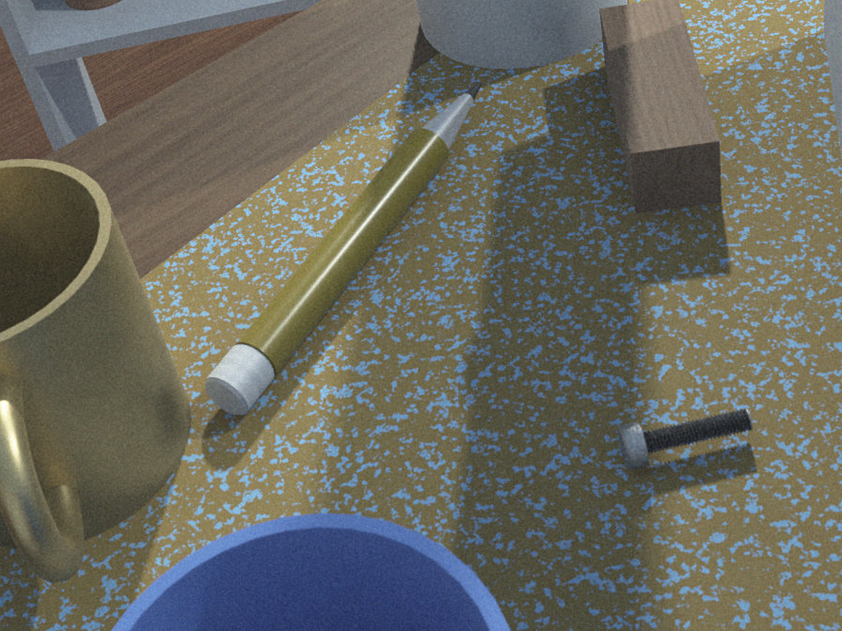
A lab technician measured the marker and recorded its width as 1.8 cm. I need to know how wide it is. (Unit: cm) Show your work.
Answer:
Real size ≈ 1.8 cm (given)
Answer: 1.8 cm
